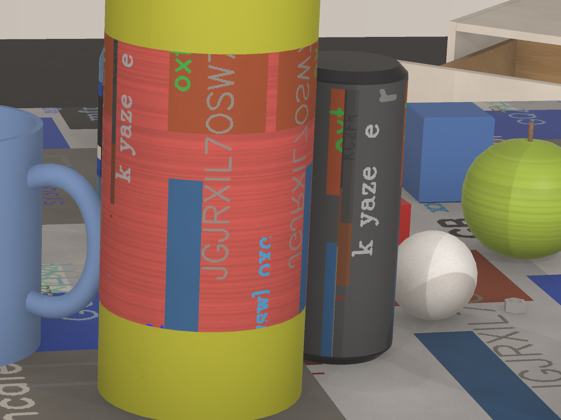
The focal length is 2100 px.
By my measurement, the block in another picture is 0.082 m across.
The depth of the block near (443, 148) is 1.199 m.
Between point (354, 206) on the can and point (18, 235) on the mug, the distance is 0.146 m.
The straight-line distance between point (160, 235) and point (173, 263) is 0.012 m.
